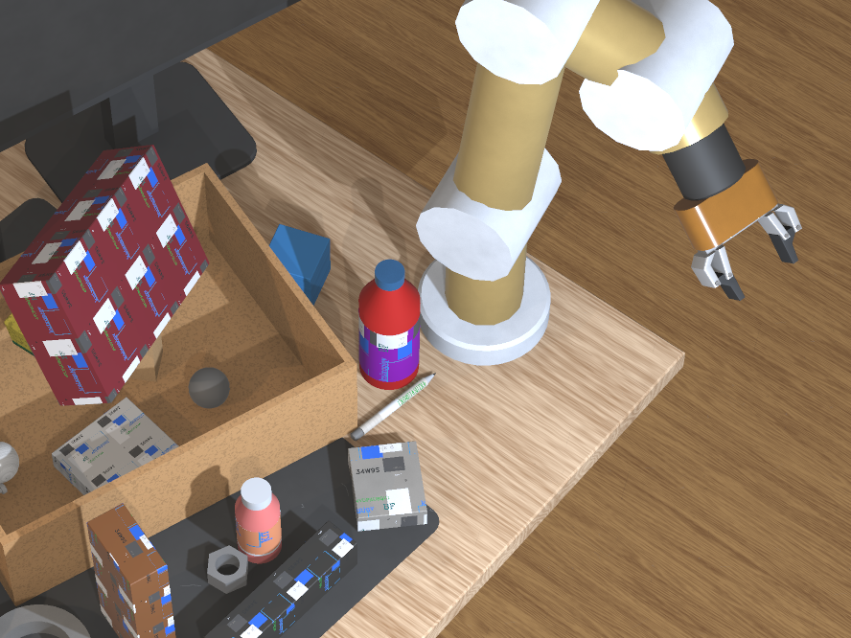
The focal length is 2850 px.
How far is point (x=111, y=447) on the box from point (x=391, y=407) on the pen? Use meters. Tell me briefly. Just about 0.29 metres.
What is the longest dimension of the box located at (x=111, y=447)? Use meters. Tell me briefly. I make the box located at (x=111, y=447) about 0.11 metres.
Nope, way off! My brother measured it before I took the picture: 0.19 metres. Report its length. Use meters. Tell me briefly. It's 0.19 metres.
